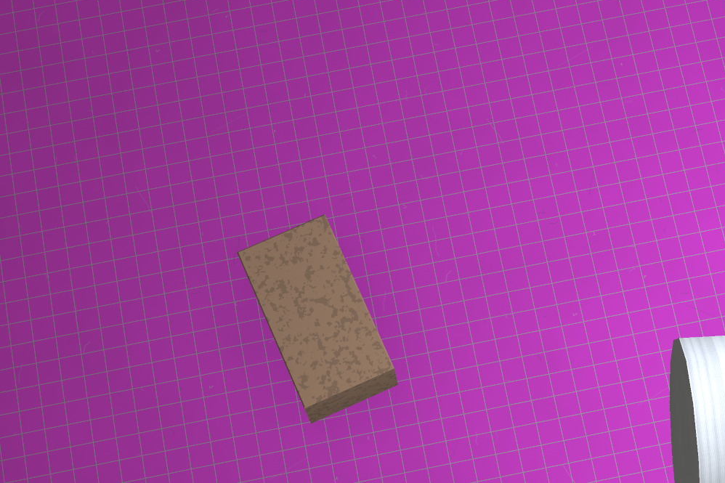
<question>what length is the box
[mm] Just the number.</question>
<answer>110</answer>
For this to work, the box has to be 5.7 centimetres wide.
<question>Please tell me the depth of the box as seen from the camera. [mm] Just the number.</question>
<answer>1095</answer>
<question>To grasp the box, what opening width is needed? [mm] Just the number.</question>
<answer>56</answer>
